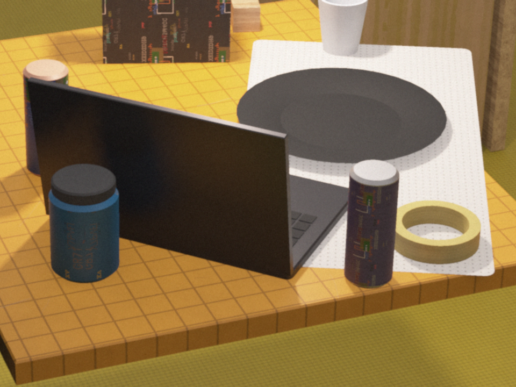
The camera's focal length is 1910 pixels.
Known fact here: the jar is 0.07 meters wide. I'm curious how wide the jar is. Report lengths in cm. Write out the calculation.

Physical size ≈ 7.0 cm (from the question)
So the width is 7.0 cm.
